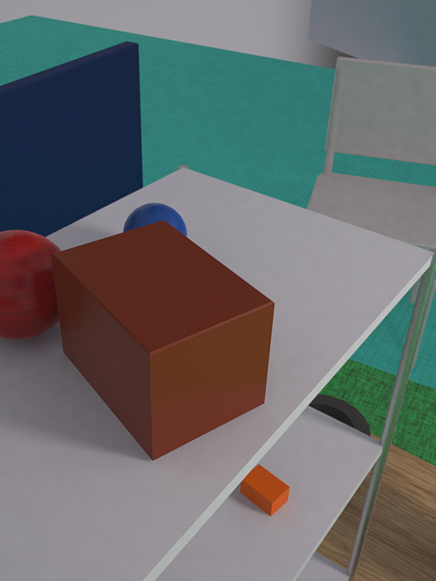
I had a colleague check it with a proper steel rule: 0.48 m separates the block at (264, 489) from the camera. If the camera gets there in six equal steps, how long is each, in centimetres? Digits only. 8
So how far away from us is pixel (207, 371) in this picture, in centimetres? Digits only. 27.5
